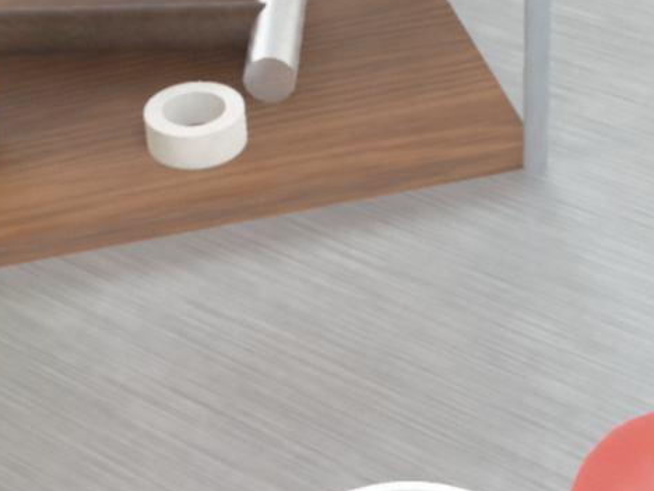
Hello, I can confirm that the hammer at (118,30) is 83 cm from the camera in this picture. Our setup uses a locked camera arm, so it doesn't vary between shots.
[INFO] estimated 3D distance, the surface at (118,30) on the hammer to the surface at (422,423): 26 cm.
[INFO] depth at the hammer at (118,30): 83 cm.
